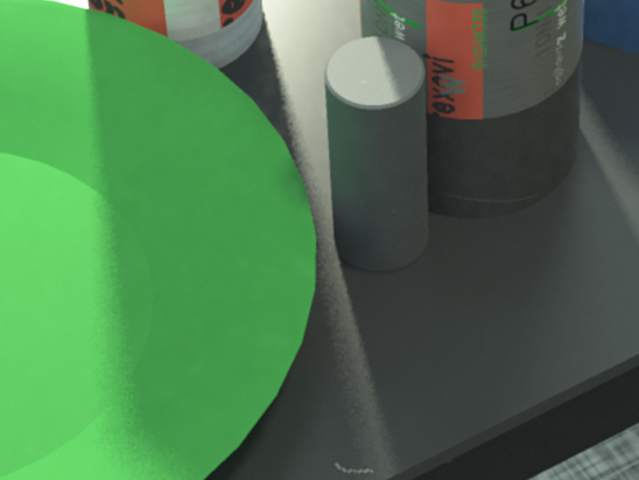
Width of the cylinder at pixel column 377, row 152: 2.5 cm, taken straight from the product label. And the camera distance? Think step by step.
True size ≈ 2.5 cm (as stated)
Edge pixels: (329, 155), (426, 153)
Apparent size = sqrt((426 - 329)^2 + (155 - 153)^2) = 97 px
Focal length ≈ 2900 px
Distance = focal length * true size / apparent size = 2900 * 2.5 / 97 = 74.7 cm
